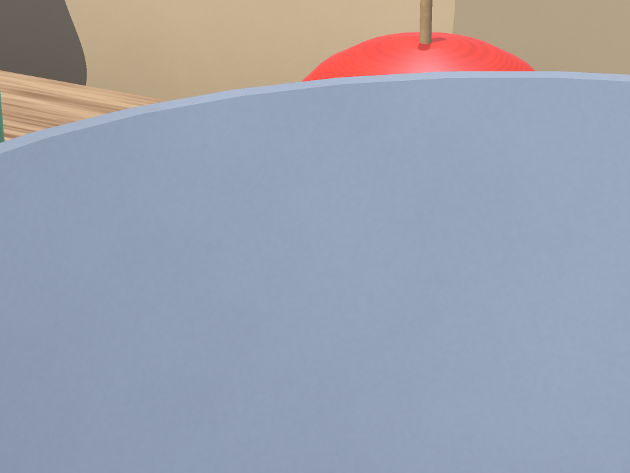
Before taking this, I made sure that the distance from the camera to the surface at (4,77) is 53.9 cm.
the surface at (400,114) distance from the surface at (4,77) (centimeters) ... 34
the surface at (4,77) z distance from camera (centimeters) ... 53.9
